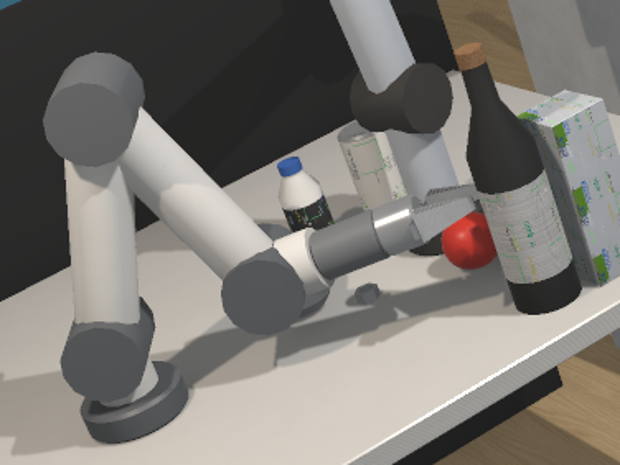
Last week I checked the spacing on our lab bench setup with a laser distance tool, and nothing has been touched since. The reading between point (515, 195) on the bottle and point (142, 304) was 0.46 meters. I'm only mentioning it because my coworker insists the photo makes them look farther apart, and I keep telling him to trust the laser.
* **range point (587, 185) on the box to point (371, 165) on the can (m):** 0.44
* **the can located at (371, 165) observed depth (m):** 2.21
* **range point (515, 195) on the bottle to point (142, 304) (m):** 0.46
